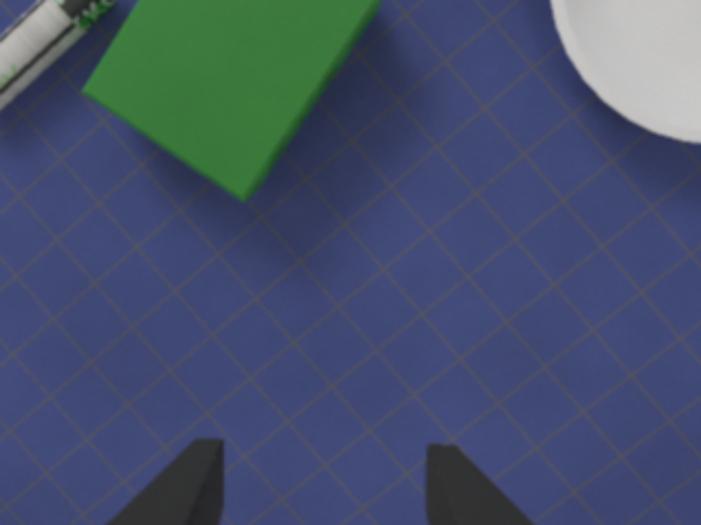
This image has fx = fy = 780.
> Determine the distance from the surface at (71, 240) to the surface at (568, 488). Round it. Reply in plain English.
The surface at (71, 240) and the surface at (568, 488) are 16 cm apart.
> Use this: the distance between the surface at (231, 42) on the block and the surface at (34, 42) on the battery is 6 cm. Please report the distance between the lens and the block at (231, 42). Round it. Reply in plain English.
In camera coordinates, the block at (231, 42) has a depth of 19 cm.
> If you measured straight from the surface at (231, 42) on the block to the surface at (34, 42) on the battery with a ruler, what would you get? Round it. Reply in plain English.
In the real scene, the surface at (231, 42) on the block and the surface at (34, 42) on the battery are separated by 6 cm, point to point.
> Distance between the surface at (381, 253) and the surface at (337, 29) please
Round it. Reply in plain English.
The segment joining the surface at (381, 253) and the surface at (337, 29) has a length of 7 cm.
